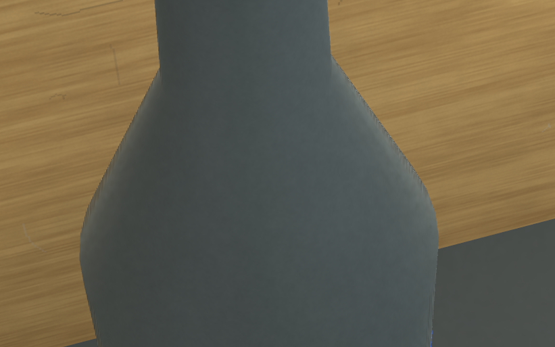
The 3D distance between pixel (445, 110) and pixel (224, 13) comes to 9.7 inches.
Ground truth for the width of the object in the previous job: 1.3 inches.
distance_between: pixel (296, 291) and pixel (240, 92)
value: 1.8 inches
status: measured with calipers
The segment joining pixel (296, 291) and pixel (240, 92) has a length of 1.8 inches.
